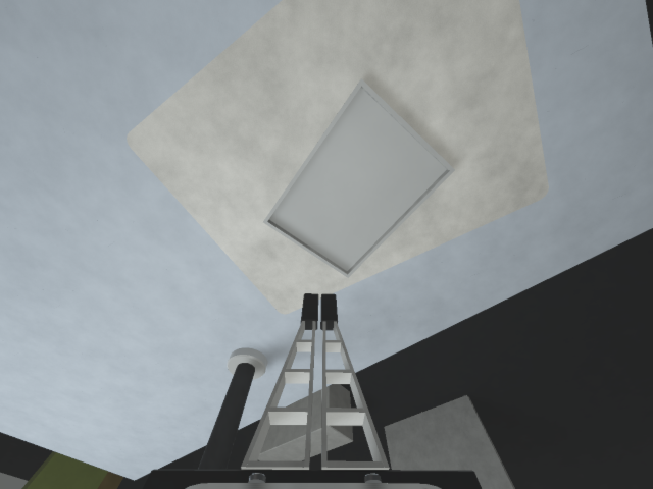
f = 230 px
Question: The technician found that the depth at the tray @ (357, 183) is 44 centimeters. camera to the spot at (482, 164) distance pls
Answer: 42 centimeters

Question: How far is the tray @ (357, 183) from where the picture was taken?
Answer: 44 centimeters

